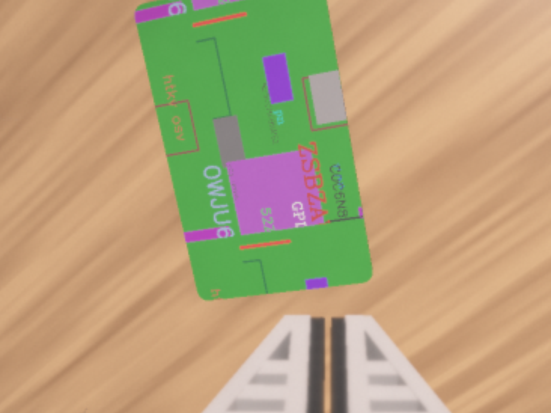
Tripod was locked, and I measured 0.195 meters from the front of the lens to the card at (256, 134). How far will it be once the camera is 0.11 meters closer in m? 0.085 meters
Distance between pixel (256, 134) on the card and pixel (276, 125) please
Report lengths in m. 0.006 meters
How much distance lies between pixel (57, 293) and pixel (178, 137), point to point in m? 0.067 meters
